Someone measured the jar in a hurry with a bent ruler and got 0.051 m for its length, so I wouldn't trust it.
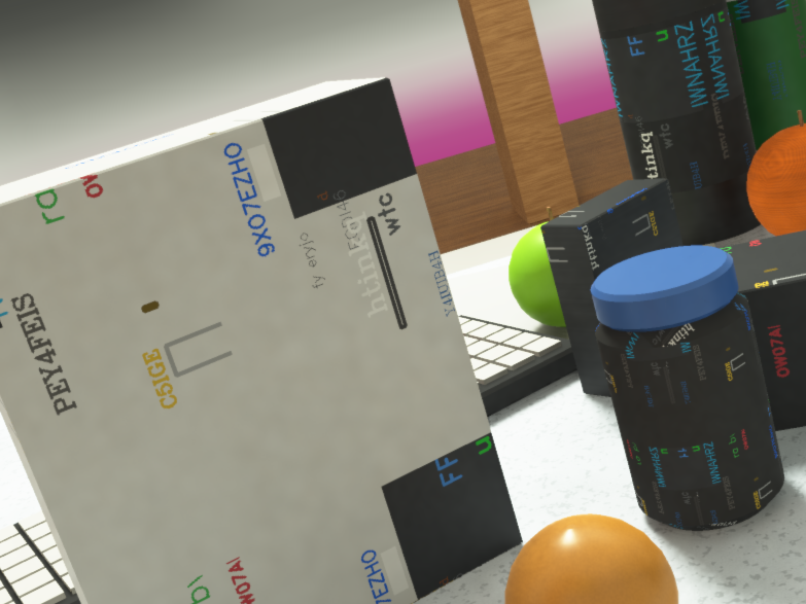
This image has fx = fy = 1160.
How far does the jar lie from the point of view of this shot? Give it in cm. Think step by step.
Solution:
True span ≈ 11.0 cm
Edge pixels: (655, 251), (724, 527)
Apparent span = sqrt((724 - 655)^2 + (527 - 251)^2) = 284 px
Distance = focal length * true span / apparent span = 1160 * 11.0 / 284 = 44.9 cm
